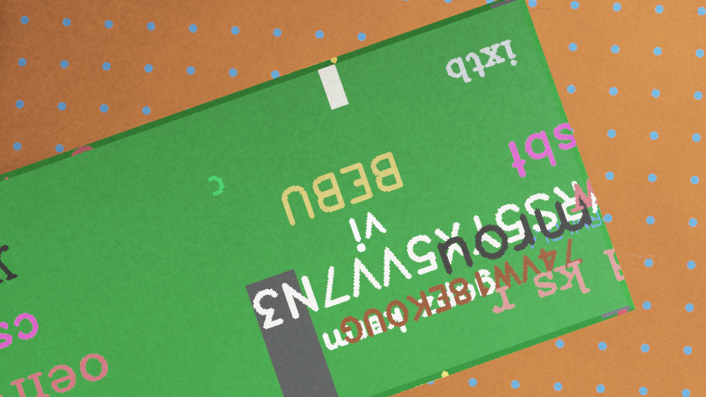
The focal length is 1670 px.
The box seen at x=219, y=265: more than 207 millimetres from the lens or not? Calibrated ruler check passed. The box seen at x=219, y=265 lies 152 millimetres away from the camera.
no

